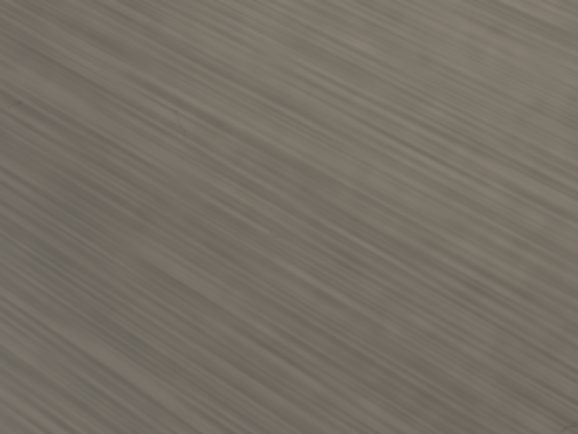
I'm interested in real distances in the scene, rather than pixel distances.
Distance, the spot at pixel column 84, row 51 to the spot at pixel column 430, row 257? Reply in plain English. Roughly 105 mm.
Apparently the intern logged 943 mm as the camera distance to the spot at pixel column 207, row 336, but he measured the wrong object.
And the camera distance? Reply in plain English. About 263 mm from the camera.
